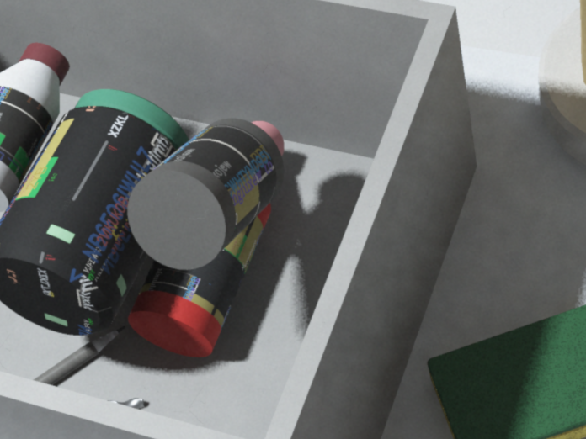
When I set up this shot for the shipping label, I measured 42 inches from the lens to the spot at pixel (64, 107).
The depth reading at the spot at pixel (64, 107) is 42 inches.
